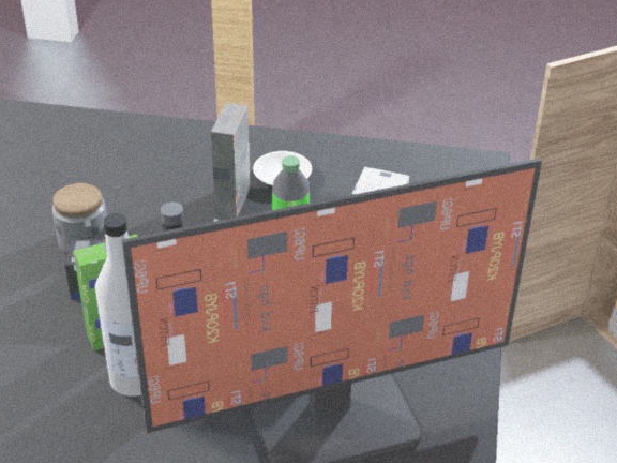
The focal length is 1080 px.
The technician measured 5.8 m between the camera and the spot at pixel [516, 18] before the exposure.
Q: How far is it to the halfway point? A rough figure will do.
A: 2.9 m
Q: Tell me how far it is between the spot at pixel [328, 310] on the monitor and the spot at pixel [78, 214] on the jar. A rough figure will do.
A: approximately 0.7 m
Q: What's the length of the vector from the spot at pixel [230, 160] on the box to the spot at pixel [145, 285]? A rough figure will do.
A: approximately 0.8 m
